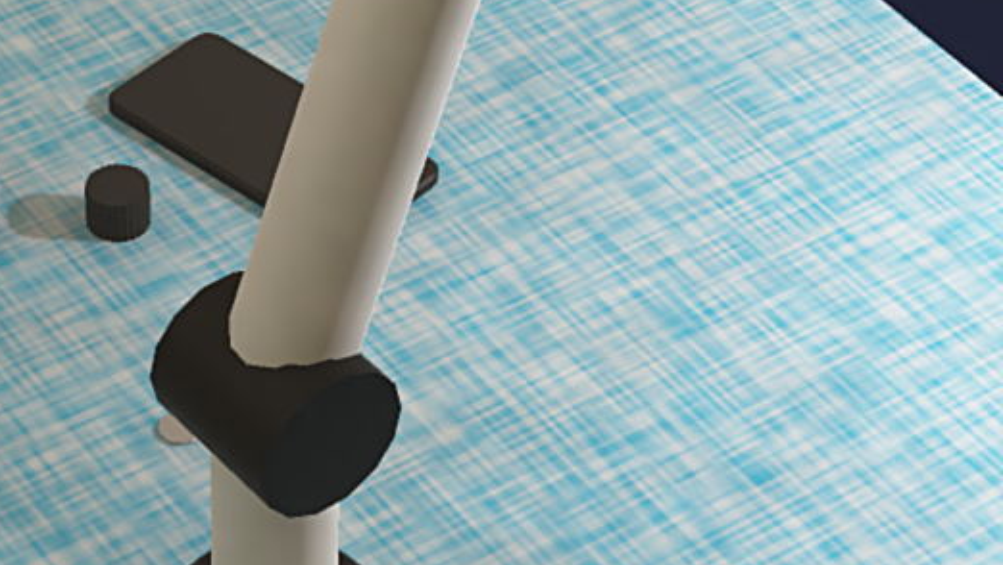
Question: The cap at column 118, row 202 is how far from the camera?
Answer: Roughly 1.69 m.

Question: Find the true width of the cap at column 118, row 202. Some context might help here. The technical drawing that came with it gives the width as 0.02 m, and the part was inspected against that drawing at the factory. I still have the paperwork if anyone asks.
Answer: 0.02 m.

